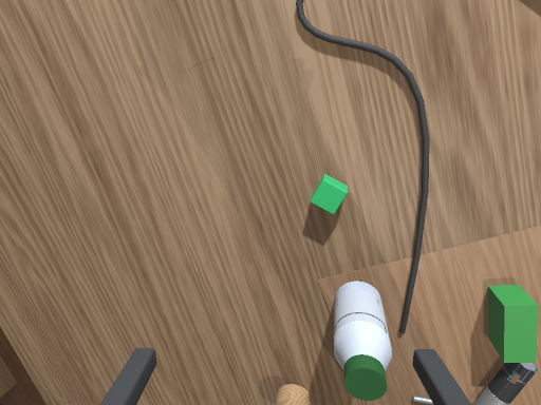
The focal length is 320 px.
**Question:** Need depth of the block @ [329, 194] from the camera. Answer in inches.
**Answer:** 11

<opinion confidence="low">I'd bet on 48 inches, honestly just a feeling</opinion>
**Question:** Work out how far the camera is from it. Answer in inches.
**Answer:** 11

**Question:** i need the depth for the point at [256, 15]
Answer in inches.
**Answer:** 10

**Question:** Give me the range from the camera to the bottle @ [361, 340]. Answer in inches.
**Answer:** 10

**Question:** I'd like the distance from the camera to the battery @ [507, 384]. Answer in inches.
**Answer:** 12

